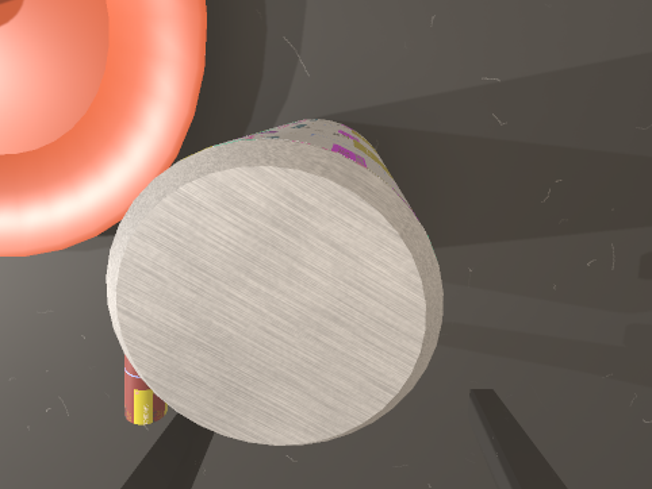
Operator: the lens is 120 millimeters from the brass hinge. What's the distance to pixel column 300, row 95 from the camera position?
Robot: ~181 millimeters
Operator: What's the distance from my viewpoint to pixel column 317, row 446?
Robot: ~241 millimeters
